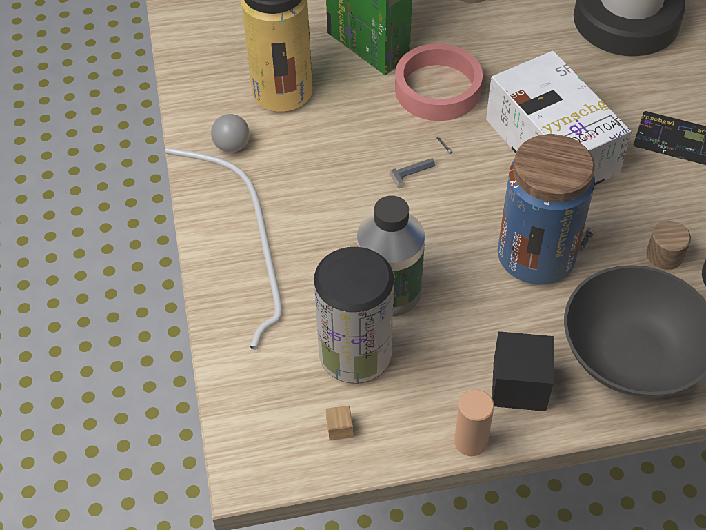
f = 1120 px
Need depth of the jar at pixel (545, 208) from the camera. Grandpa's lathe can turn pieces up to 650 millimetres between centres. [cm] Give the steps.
True span: about 7.2 cm
Endpoints: (505, 199), (585, 219)
Span in pixels = sqrt((585 - 505)^2 + (219 - 199)^2) = 82 px
Distance from the camera = focal length * true span / span in pixels = 1120 * 7.2 / 82 = 98.3 cm
